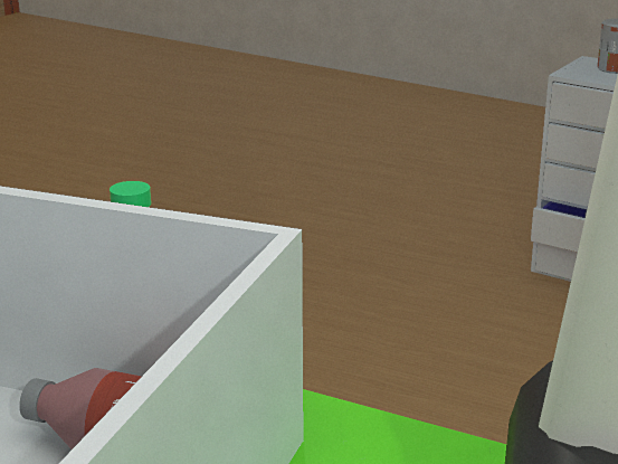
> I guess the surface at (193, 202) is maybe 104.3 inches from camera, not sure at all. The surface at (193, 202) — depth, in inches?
116.1
